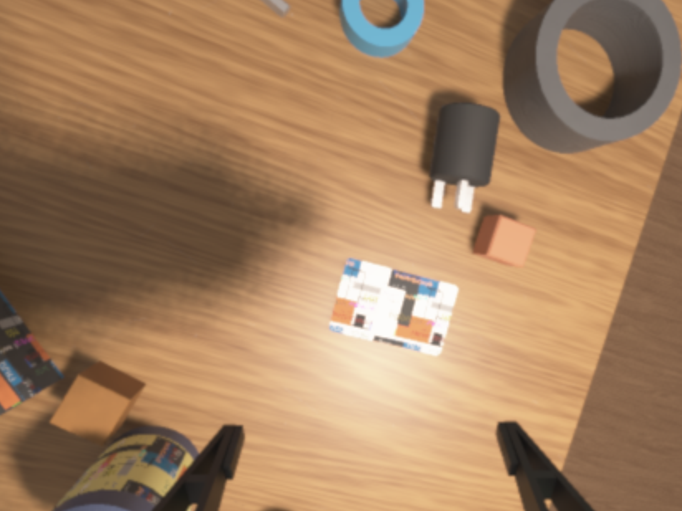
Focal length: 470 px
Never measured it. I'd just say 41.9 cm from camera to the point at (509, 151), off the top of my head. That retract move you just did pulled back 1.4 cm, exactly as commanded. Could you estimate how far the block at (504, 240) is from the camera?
31.3 cm.
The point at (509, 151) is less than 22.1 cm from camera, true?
No.
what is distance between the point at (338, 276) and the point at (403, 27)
17.1 cm.
